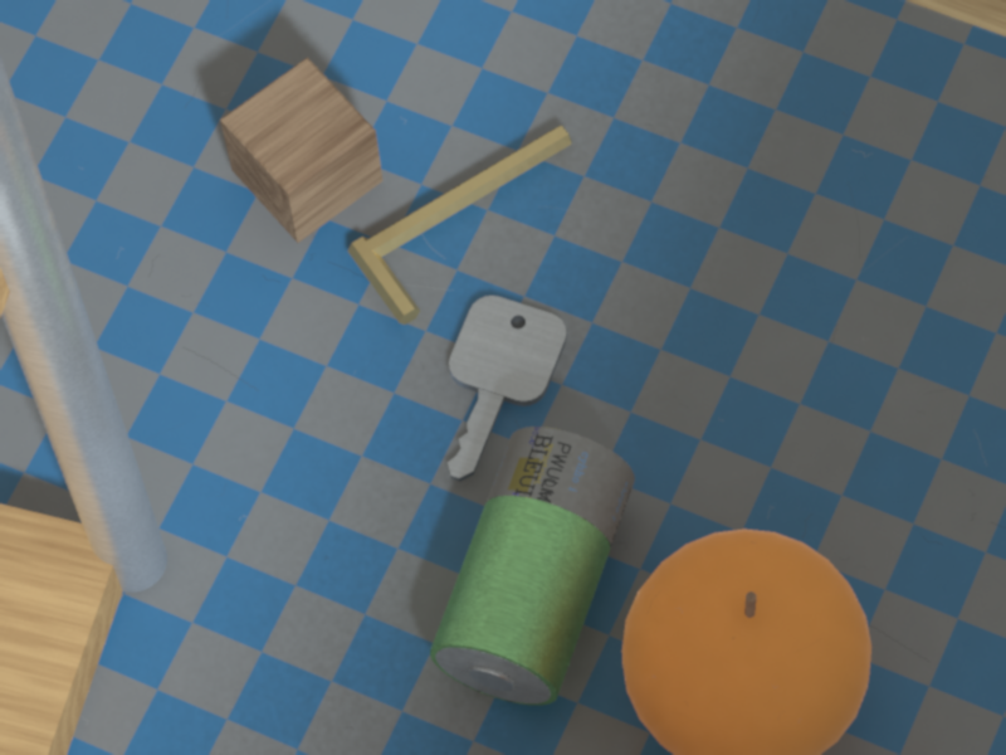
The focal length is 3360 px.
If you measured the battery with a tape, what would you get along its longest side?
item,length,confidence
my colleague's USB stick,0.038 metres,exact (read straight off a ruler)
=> approx. 0.068 metres
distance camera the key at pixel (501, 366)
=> approx. 0.868 metres
